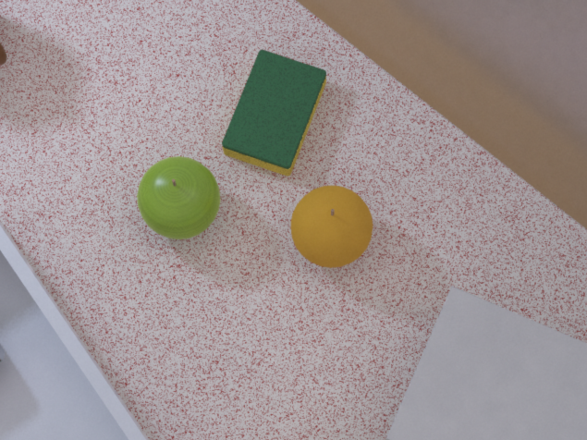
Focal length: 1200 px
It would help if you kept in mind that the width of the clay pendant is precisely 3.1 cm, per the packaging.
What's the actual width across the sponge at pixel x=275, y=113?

6.6 cm

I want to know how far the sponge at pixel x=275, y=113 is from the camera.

105.3 cm

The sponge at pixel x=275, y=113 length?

10.1 cm

